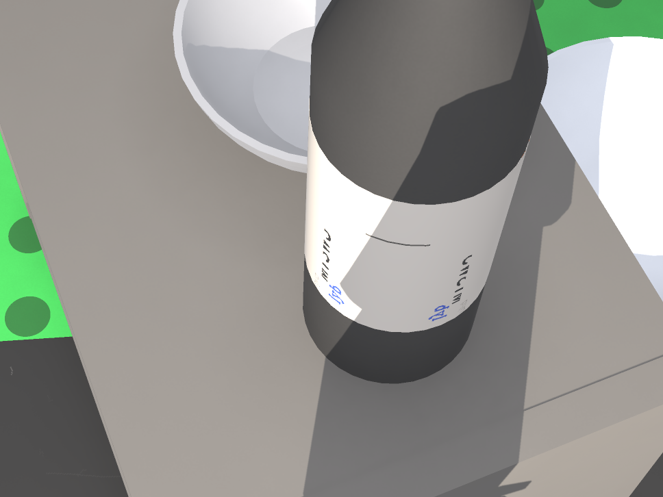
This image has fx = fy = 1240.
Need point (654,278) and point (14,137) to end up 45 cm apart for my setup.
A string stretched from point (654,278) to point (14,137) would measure 34.9 cm.
